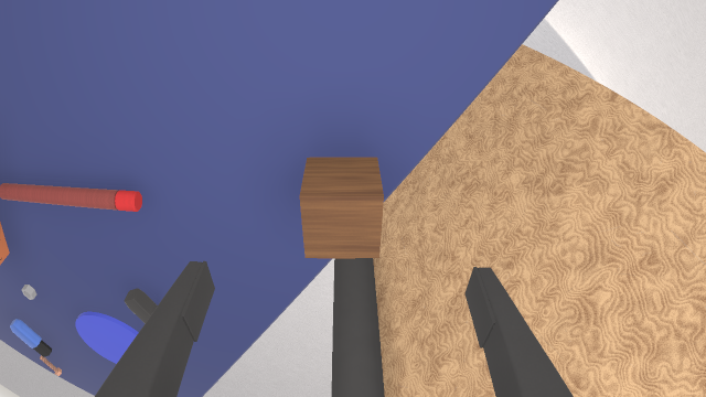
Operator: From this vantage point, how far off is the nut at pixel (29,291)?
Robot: ~8.8 inches.
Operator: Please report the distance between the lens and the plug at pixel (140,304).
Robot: ~8.5 inches.
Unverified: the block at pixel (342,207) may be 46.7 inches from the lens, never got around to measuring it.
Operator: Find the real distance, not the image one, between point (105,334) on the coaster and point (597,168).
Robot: ~23.3 inches.
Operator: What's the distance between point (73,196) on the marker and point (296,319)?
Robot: ~49.7 inches.
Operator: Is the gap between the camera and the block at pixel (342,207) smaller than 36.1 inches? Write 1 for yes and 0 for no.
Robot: 1
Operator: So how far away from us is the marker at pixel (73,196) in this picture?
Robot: ~6.6 inches.
